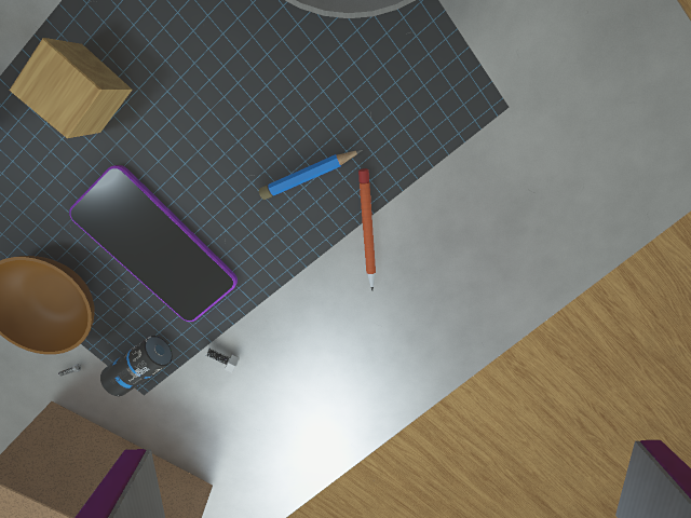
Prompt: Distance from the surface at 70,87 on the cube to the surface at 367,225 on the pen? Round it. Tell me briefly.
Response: Just about 24 centimeters.

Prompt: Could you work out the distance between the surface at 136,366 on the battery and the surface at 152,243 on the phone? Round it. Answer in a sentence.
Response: I get 12 centimeters.

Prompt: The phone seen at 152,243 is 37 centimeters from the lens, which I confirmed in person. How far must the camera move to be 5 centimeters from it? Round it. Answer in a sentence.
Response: Going by the figure you gave, it's 32 centimeters.

